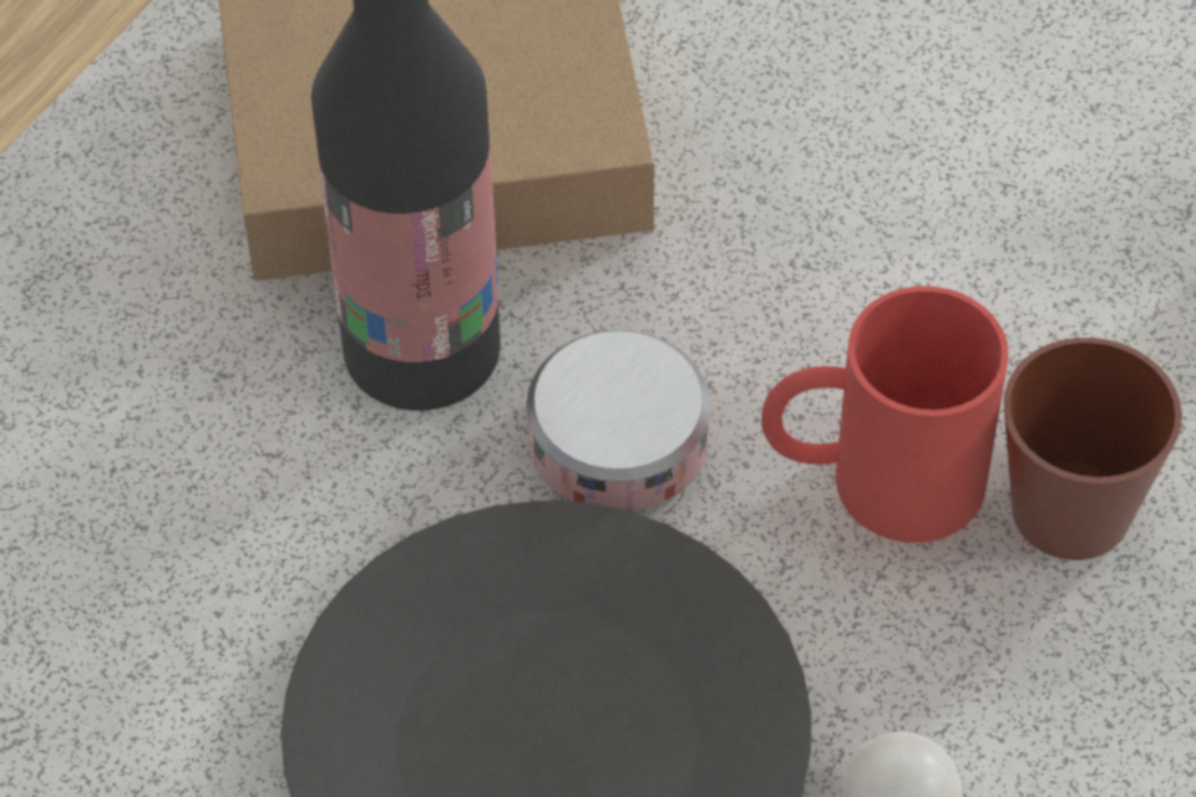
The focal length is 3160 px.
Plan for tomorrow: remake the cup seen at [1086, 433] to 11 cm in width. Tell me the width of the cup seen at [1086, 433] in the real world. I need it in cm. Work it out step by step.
Depth ~ 139.3 cm
Edge pixels: (1003, 404), (1151, 484)
Apparent span = sqrt((1151 - 1003)**2 + (484 - 404)**2) = 168 px
True span = depth * apparent span / focal length = 139.3 * 168 / 3160 = 7.4 cm
